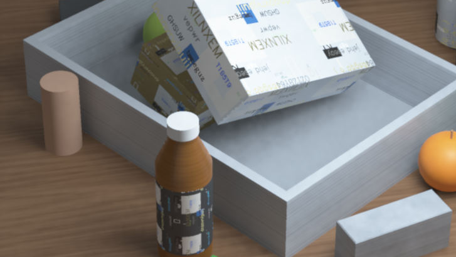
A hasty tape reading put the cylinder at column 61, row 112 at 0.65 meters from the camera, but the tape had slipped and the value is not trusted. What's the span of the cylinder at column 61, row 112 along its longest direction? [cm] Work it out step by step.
Depth: about 157.1 cm
Opposite edges: (58, 71), (64, 155)
Apparent size = sqrt((64 - 58)^2 + (155 - 71)^2) = 84 px
Focal length: about 1480 px
True size = depth * apparent size / focal length = 157.1 * 84 / 1480 = 8.9 cm
